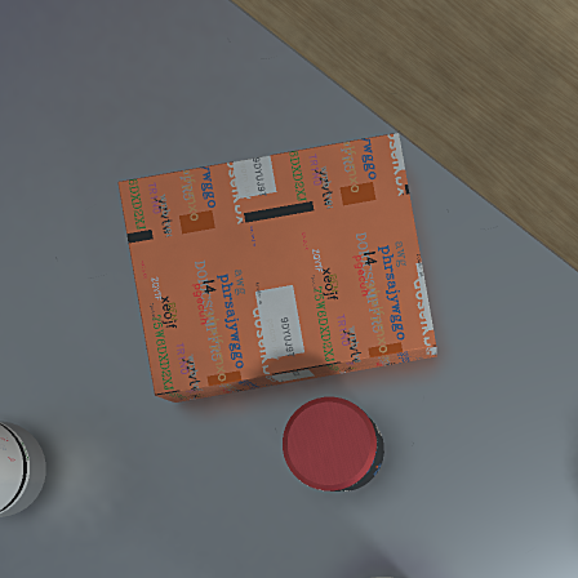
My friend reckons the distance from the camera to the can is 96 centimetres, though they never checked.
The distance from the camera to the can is 90.1 centimetres.
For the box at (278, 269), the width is 21 centimetres.
